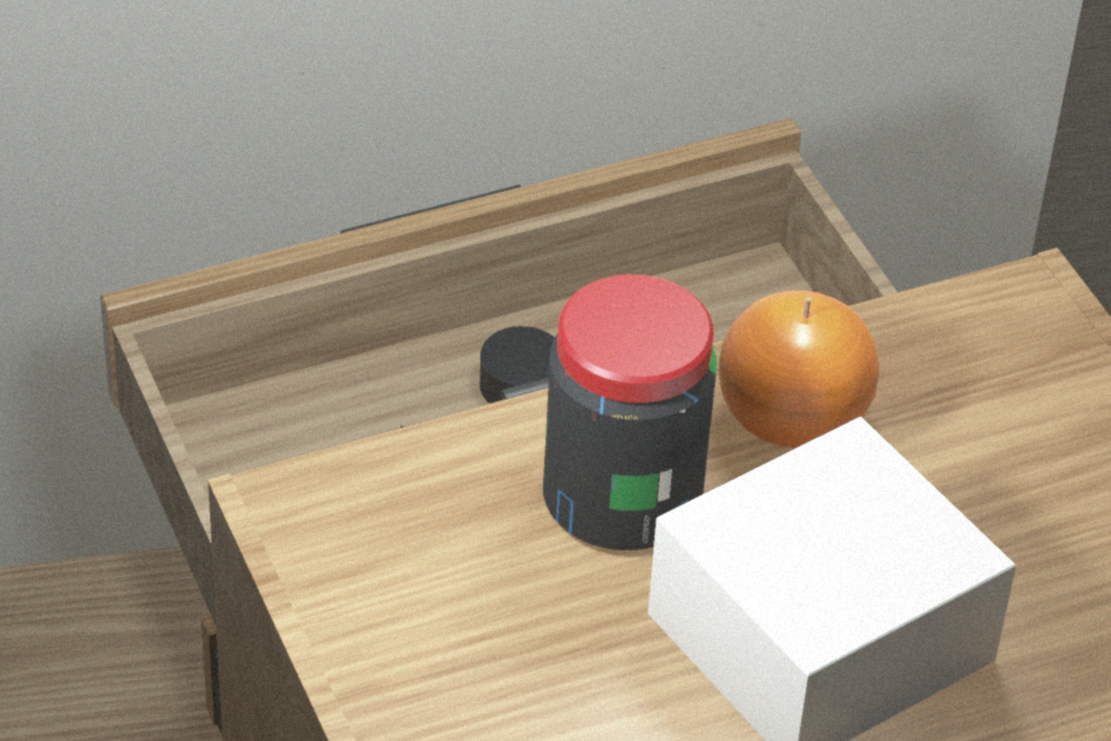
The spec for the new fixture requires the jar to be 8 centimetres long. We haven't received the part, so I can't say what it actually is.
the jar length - 12 centimetres
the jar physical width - 7 centimetres
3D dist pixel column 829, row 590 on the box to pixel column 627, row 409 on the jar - 11 centimetres
